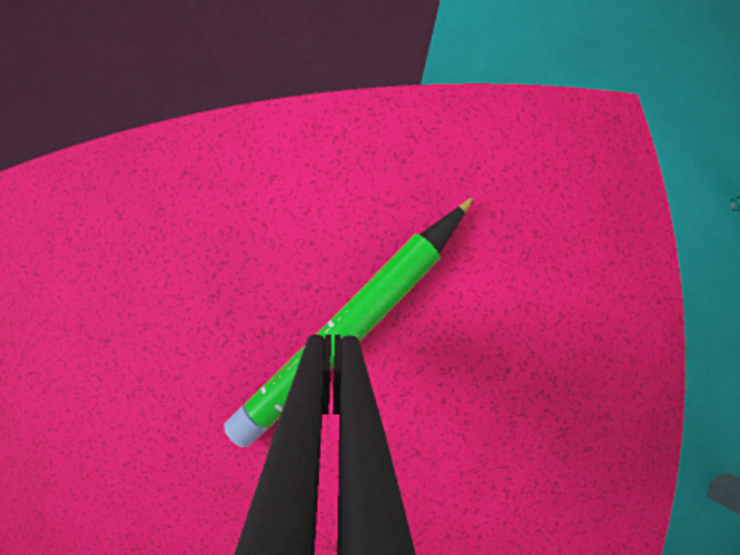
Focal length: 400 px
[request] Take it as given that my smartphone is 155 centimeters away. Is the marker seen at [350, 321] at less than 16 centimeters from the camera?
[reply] yes
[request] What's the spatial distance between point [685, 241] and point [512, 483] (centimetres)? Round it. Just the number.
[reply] 135
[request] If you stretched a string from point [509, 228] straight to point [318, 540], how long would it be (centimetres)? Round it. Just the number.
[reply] 15
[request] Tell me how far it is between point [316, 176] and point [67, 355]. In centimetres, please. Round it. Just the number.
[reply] 14
